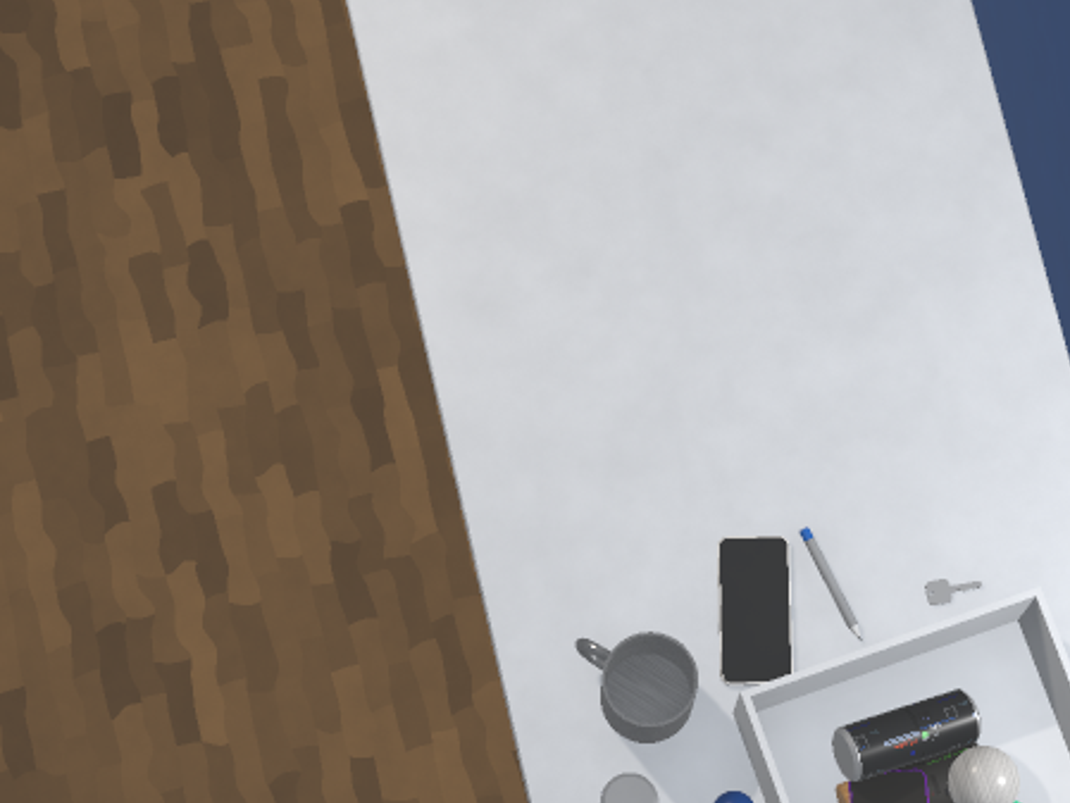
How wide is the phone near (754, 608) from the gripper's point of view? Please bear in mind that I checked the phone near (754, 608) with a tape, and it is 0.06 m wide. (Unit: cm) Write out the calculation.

Real span ~ 6.0 cm, as given
No estimate is needed, so the answer is 6.0 cm.
